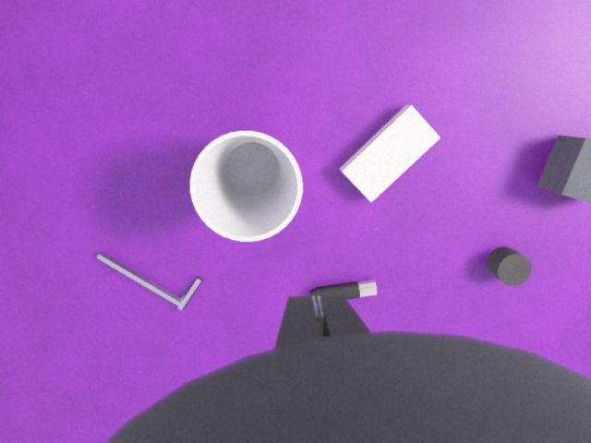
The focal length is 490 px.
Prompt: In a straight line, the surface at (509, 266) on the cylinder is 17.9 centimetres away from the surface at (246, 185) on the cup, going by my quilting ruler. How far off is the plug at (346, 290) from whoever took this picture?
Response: 32.6 centimetres

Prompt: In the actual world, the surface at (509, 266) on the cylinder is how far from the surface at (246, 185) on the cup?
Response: 17.9 centimetres

